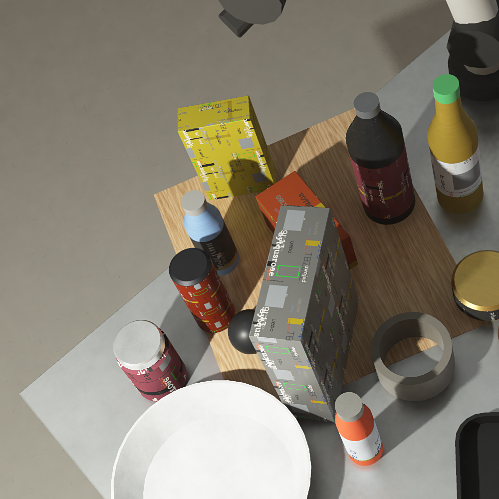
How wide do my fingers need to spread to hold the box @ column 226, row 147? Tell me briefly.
Just about 0.3 ft.
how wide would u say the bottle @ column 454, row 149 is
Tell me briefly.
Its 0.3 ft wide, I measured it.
0.3 ft
